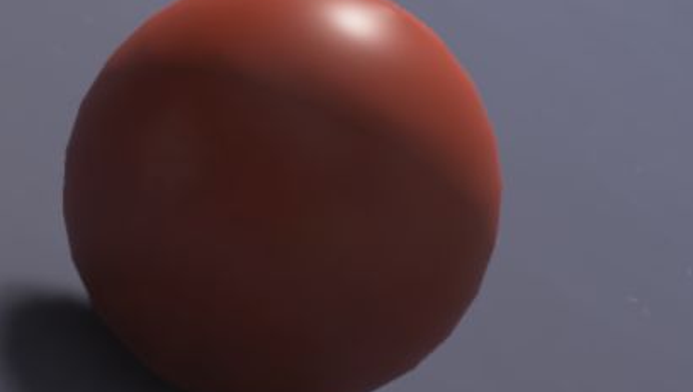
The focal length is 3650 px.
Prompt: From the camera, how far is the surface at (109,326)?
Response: 47 cm

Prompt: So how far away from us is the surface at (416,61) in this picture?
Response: 46 cm

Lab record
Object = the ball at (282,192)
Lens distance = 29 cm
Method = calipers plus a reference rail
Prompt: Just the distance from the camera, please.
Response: 29 cm

